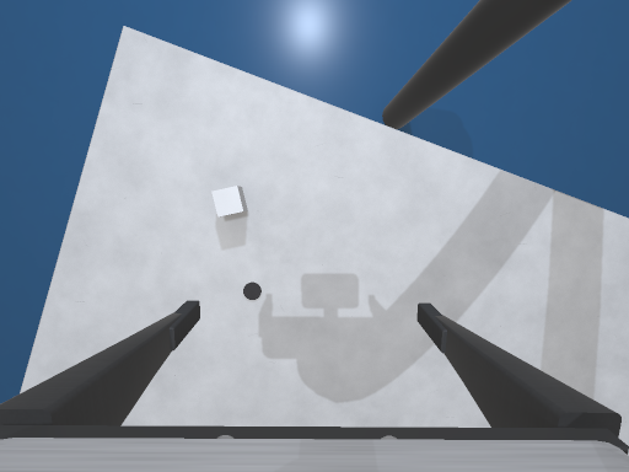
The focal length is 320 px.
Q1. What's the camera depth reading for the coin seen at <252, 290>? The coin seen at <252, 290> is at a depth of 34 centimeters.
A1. 34 centimeters

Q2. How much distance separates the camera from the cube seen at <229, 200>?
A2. 30.6 centimeters

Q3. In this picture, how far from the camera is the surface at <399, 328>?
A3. 35.3 centimeters

